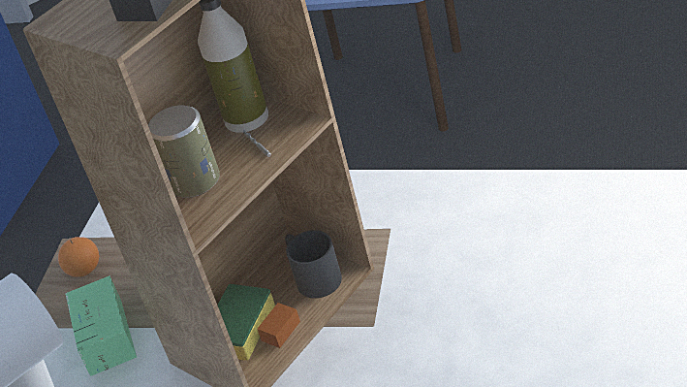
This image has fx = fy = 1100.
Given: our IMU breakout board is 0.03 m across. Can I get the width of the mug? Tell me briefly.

Approximately 0.07 m.

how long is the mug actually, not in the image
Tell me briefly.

Roughly 0.1 m at its longest.

